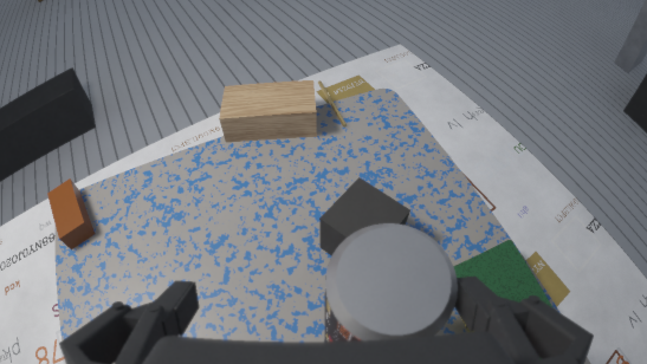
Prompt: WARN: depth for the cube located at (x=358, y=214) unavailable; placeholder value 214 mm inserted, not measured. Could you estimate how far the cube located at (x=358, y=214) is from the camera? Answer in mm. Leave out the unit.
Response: 257

